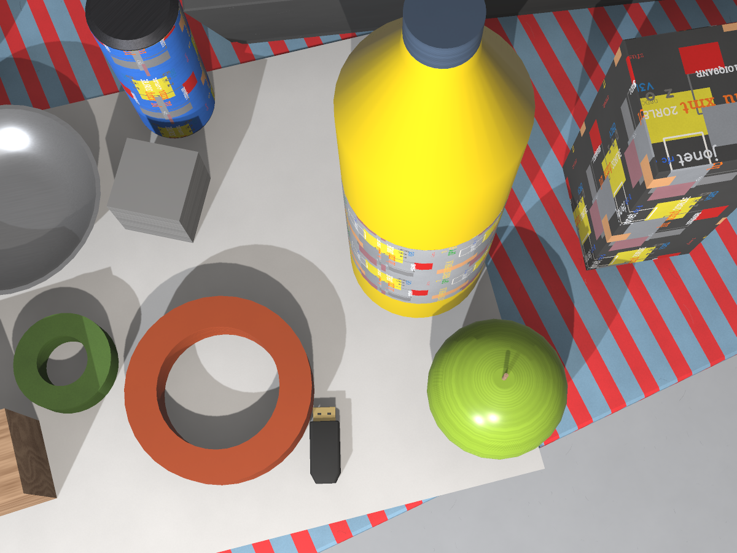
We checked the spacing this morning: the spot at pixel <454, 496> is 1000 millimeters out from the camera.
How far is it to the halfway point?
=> 500 millimeters
